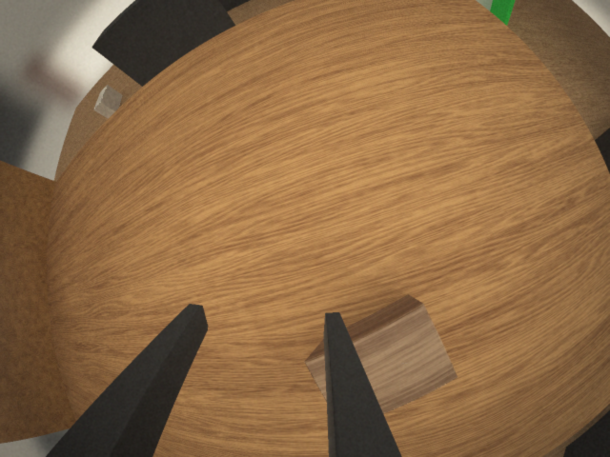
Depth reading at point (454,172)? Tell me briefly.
The camera sees point (454,172) at a depth of 0.191 metres.
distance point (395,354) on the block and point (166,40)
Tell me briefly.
The 3D distance between point (395,354) on the block and point (166,40) comes to 1.297 metres.
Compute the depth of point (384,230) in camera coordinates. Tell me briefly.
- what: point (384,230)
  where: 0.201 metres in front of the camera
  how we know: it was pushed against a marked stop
In camera coordinates, point (384,230) has a depth of 0.201 metres.
